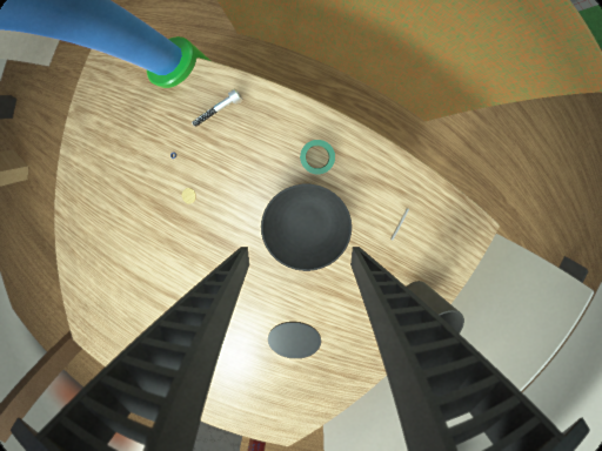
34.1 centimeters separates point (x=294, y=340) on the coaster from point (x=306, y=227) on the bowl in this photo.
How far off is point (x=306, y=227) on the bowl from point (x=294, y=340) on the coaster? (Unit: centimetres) 34.1
